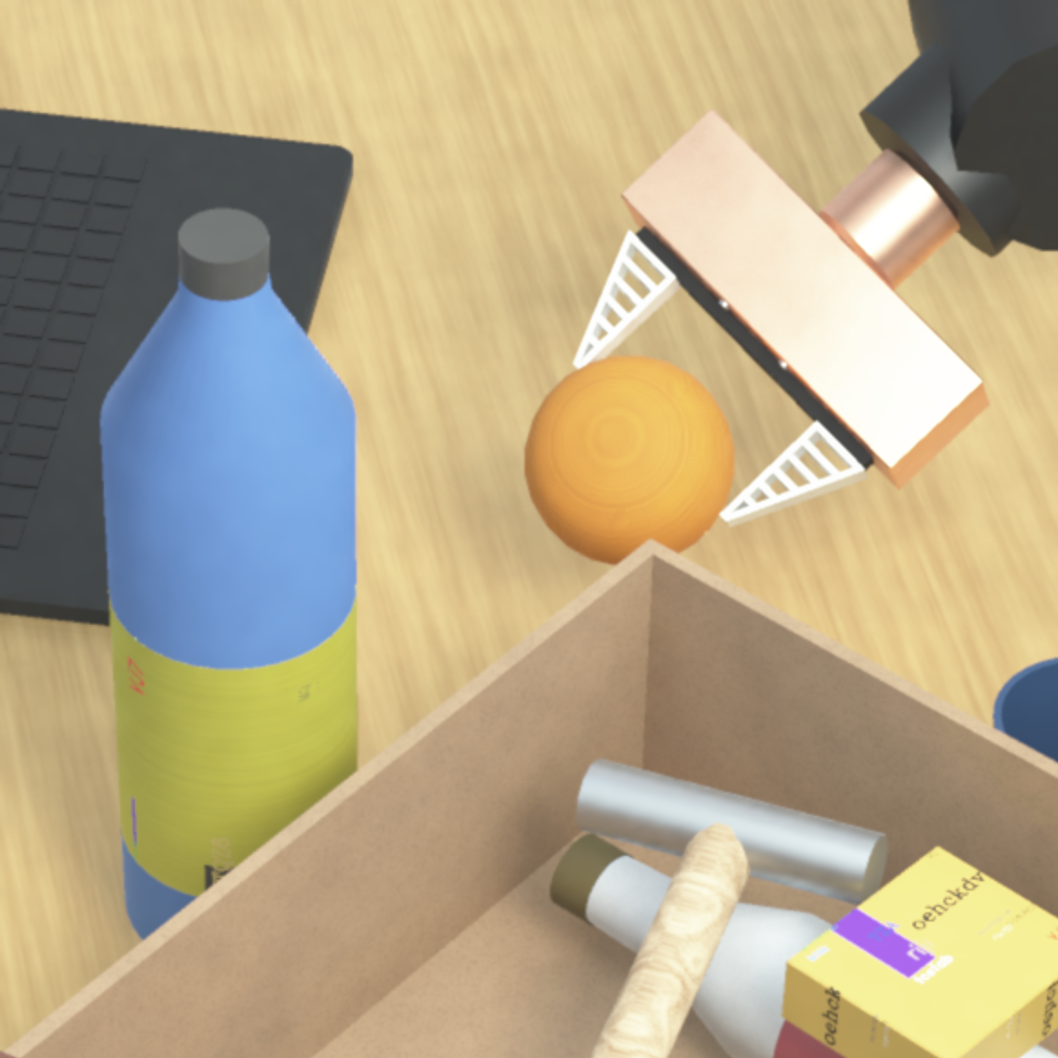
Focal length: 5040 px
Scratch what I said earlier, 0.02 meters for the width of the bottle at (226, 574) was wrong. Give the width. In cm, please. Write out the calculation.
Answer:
Distance ≈ 176.8 cm
Opposite edges: (108, 578), (355, 565)
Size in pixels = √((355 − 108)² + (578 − 565)²) = 247 px
Real size = distance × size in pixels / focal length = 176.8 × 247 / 5040 = 8.7 cm
